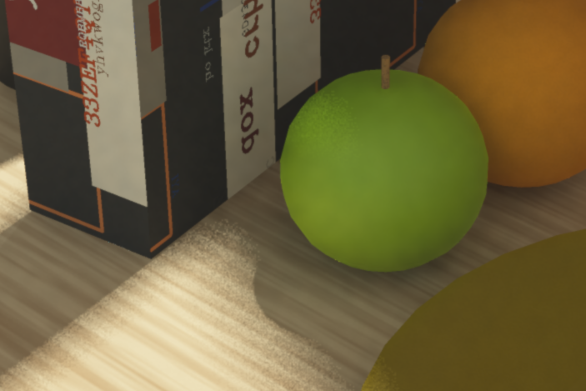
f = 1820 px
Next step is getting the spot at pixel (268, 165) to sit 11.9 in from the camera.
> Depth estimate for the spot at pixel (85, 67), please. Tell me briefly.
In camera coordinates, the spot at pixel (85, 67) has a depth of 21.4 in.
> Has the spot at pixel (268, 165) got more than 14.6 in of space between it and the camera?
Yes
